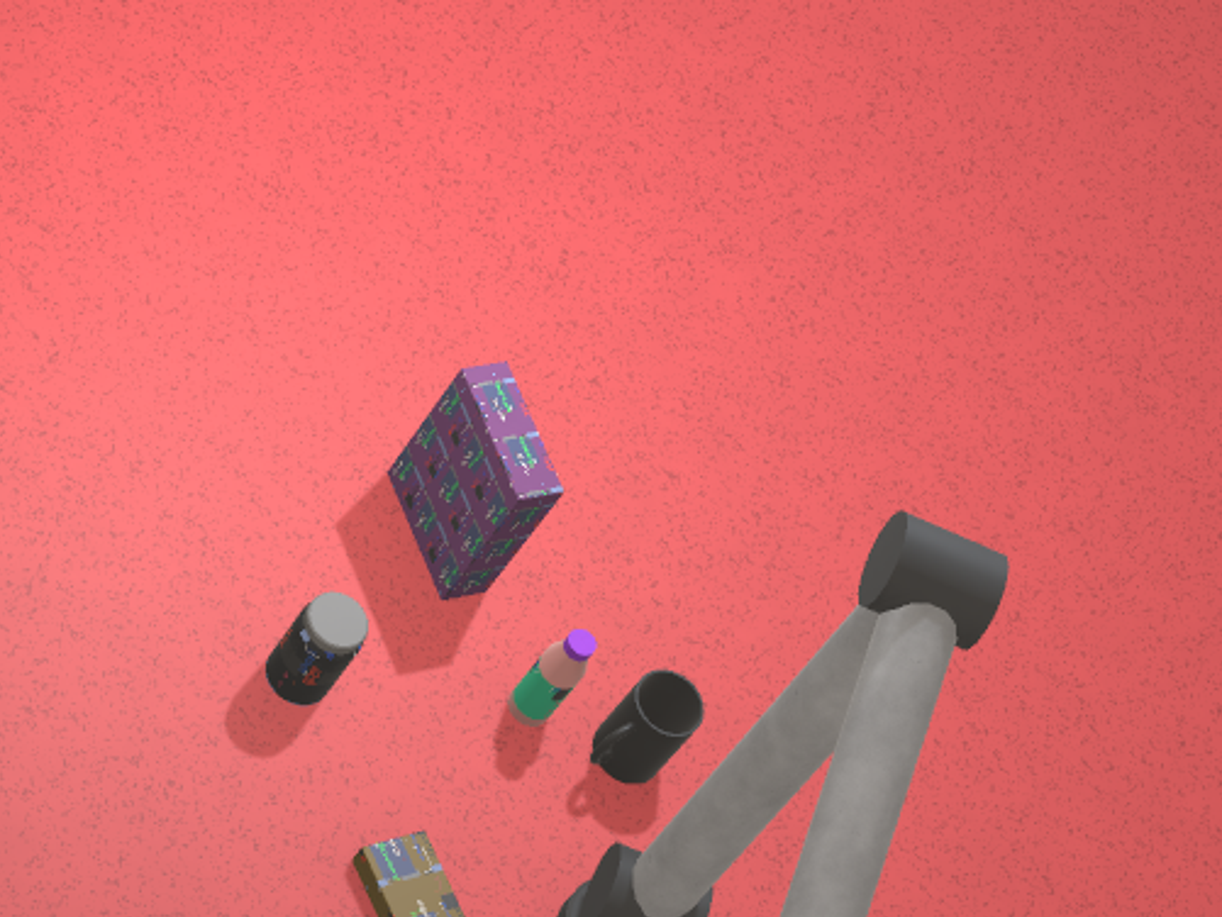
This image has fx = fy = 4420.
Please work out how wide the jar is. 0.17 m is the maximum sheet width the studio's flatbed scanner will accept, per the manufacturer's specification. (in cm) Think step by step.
Distance from the camera ~ 429.0 cm
Endpoints: (289, 627), (345, 670)
Size in the image = sqrt((345 - 289)**2 + (670 - 627)**2) = 71 px
True size = distance from the camera * size in the image / focal length = 429.0 * 71 / 4420 = 6.9 cm
